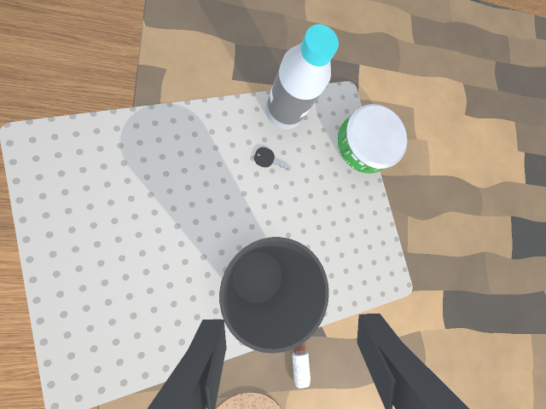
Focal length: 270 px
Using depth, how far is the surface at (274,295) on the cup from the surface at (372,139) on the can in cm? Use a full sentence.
The distance from the surface at (274,295) on the cup to the surface at (372,139) on the can is 22.4 centimeters.
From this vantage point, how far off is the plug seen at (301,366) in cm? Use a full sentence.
The camera sees the plug seen at (301,366) at a depth of 30.1 centimeters.
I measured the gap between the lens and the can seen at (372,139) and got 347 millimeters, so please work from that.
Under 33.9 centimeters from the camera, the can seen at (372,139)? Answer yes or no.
no
